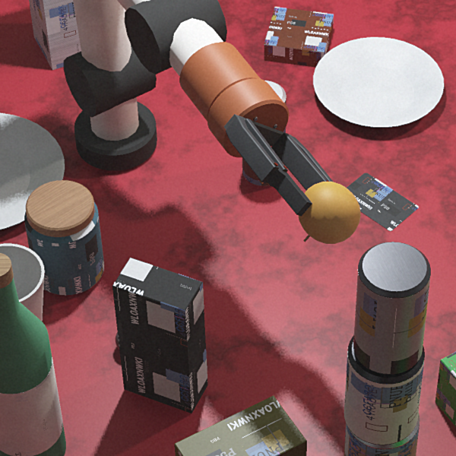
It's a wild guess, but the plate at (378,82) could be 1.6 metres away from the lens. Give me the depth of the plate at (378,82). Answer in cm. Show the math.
True size ≈ 16.6 cm
Edge pixels: (313, 82), (443, 82)
Size in pixels = 443 - 313 = 130 px
Focal length ≈ 1650 px
Distance = focal length × true size / size in pixels = 1650 × 16.6 / 130 = 210.7 cm
